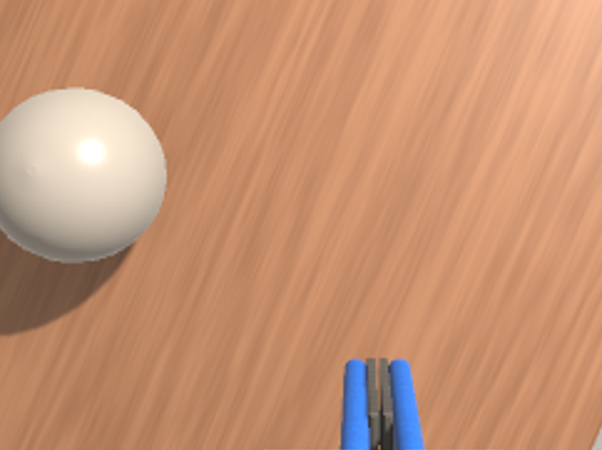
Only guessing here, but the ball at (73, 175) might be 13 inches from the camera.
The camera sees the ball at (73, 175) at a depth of 11 inches.
